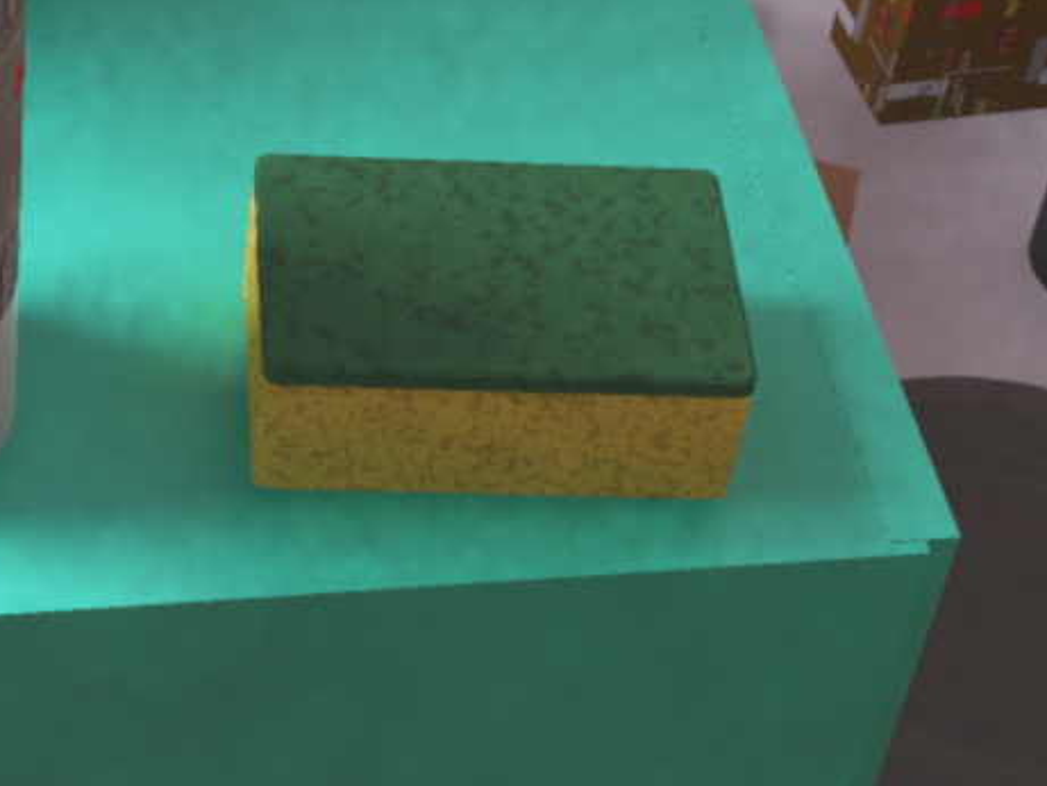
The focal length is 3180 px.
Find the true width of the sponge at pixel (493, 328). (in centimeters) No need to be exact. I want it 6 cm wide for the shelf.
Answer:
I'd put it at 7 cm.
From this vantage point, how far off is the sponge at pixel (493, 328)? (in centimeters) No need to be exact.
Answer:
Approximately 66 cm.
